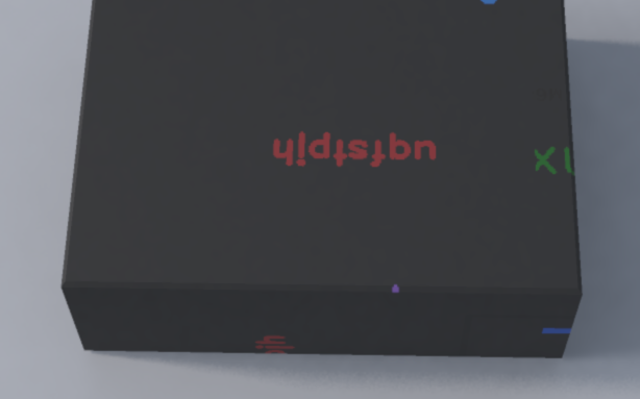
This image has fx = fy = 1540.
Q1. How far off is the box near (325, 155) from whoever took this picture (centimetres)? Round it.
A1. Roughly 27cm from the viewpoint.

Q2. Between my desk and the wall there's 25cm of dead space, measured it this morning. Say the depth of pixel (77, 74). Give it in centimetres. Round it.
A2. Looks like 32cm.

